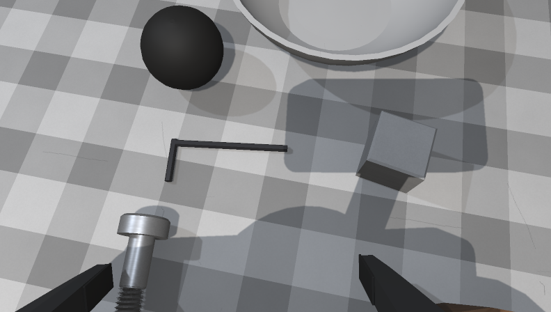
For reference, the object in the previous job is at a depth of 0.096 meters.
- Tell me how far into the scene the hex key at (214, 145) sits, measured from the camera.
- 0.192 meters
